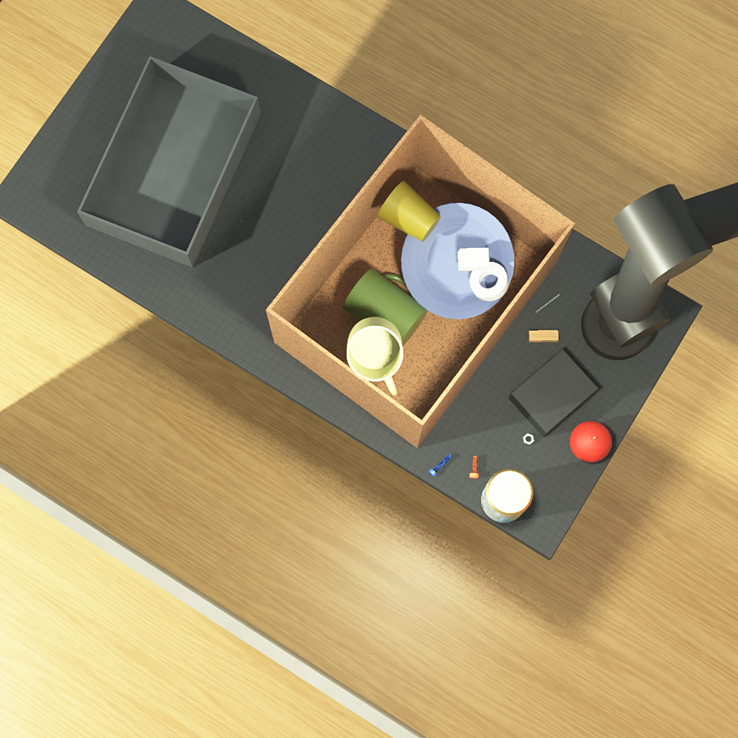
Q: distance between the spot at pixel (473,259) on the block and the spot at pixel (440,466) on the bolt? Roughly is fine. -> About 0.3 m apart.
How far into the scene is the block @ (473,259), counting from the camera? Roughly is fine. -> 2.3 m or so.
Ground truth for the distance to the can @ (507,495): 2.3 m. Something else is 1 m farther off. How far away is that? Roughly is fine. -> Going by the figure you gave, it's 3.3 m.
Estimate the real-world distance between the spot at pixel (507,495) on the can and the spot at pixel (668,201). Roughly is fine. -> 0.6 m
